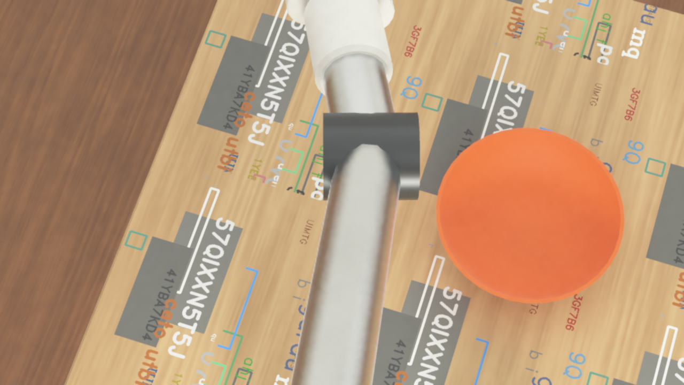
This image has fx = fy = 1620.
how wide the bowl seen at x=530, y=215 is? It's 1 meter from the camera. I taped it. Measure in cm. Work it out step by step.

Depth = 100.0 cm (as stated)
Opposite edges: (436, 215), (623, 215)
Apparent span = 623 − 436 = 187 px
Physical span = depth × apparent span / focal length = 100.0 × 187 / 1620 = 11.5 cm
